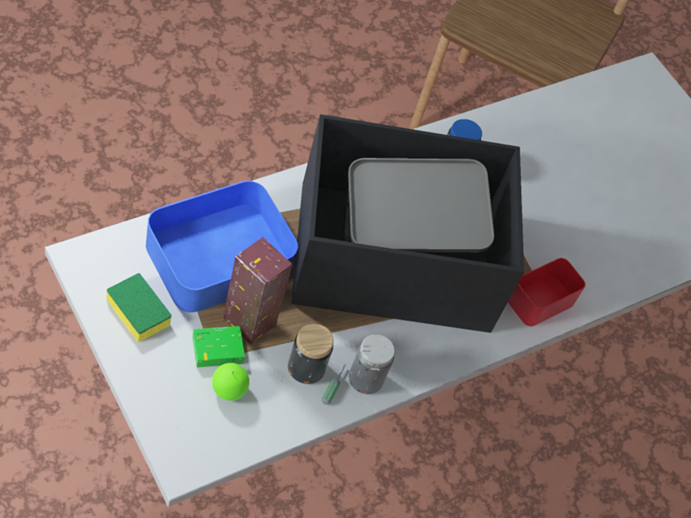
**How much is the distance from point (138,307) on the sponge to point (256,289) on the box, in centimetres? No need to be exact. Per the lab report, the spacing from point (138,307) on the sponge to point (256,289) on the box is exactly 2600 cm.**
Roughly 25 cm. The 2600 cm figure must have the wrong number or unit.

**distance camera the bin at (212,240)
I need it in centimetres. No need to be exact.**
246 cm.

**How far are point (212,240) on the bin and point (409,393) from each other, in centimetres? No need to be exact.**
49 cm.

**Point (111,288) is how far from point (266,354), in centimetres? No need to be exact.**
31 cm.

